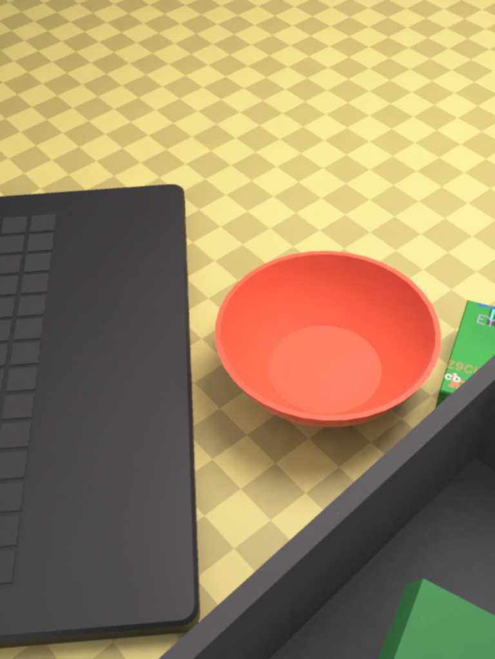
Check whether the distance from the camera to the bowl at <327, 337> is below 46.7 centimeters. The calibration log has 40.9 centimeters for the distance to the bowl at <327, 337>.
yes
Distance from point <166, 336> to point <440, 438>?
15.1 centimeters
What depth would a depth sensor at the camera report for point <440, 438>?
30.8 centimeters
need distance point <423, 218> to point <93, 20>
31.7 centimeters
